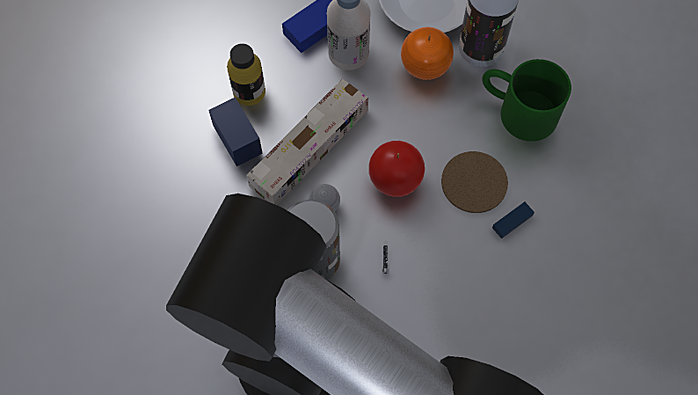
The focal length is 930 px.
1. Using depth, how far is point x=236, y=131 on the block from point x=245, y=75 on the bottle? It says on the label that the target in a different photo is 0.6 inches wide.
2.9 inches
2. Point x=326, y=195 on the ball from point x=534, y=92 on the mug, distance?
12.9 inches
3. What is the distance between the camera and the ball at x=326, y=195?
45.6 inches
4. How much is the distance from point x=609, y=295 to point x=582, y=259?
2.2 inches
